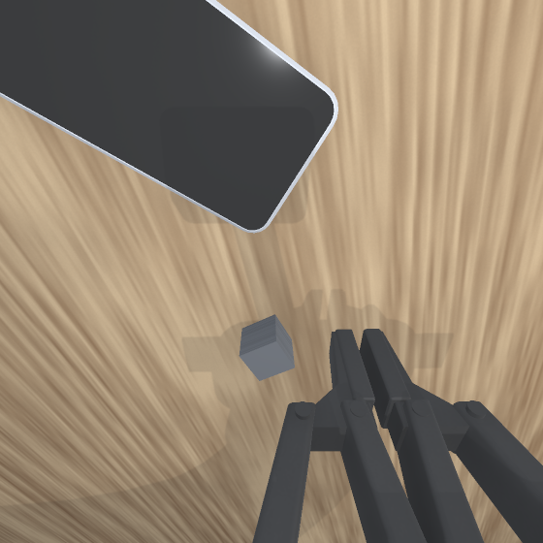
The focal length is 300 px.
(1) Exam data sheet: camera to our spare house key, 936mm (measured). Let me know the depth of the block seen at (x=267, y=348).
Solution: 158mm
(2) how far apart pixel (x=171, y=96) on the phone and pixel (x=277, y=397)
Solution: 191mm
